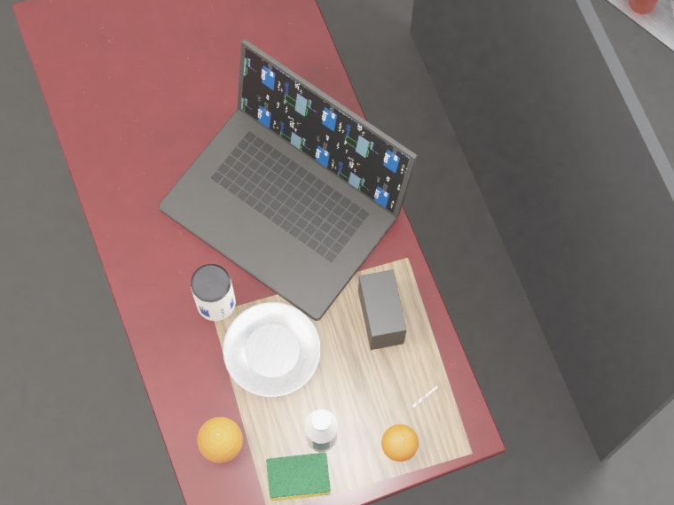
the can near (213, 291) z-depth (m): 2.3
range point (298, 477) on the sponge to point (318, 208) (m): 0.47
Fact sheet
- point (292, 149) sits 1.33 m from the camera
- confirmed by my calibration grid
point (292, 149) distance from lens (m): 1.33
